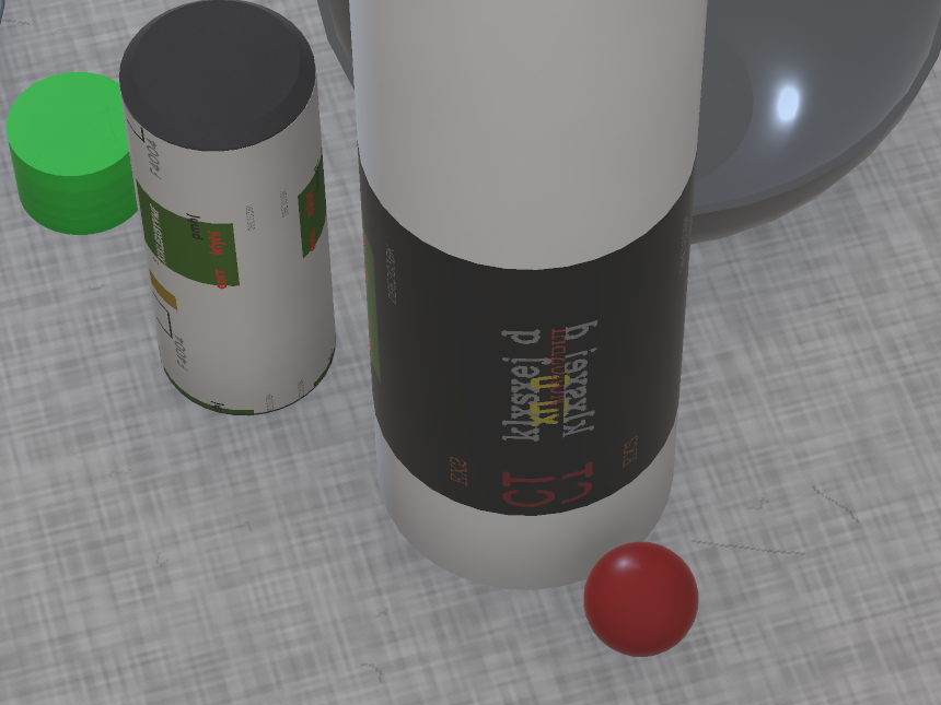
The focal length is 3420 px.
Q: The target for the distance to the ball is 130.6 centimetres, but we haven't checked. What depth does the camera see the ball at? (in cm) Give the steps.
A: Actual span ≈ 3.2 cm
Edges: (593, 567), (688, 630)
Span in pixels = √((688 − 593)² + (630 − 567)²) = 114 px
Distance = focal length × actual span ÷ span in pixels = 3420 × 3.2 ÷ 114 = 96.0 cm
